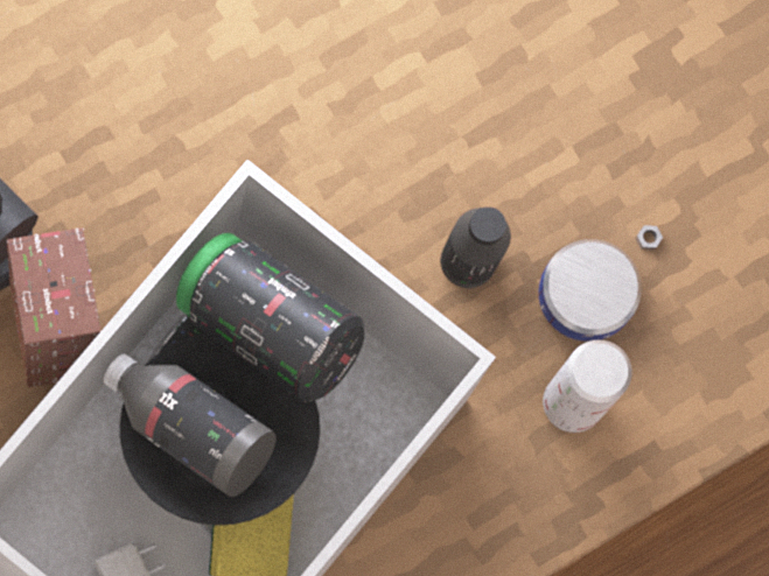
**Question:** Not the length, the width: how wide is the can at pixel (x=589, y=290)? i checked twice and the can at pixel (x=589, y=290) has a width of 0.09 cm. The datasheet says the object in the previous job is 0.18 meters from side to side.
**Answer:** Roughly 0.09 meters. The 0.09 cm figure must have the wrong number or unit.

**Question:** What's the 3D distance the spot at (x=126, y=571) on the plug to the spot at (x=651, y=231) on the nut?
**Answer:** 0.55 meters

